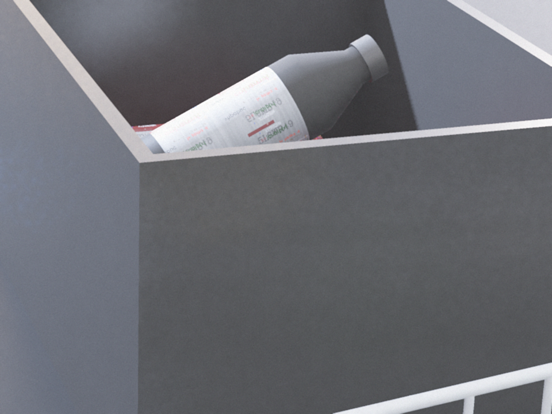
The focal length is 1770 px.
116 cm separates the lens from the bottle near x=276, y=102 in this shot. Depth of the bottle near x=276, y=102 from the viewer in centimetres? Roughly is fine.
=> 116 cm from the camera.
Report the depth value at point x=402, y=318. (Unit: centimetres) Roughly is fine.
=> 100 cm.
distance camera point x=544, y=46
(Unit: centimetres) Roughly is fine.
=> It's 189 cm away.
